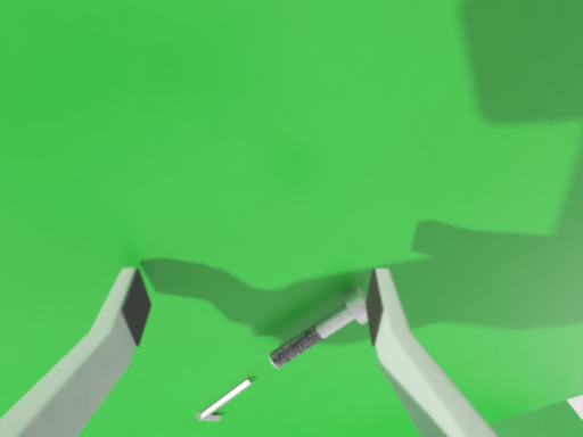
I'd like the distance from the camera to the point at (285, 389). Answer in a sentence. The point at (285, 389) sits about 23.6 centimeters away.
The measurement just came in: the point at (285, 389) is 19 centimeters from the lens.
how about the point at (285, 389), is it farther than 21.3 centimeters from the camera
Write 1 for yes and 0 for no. 0
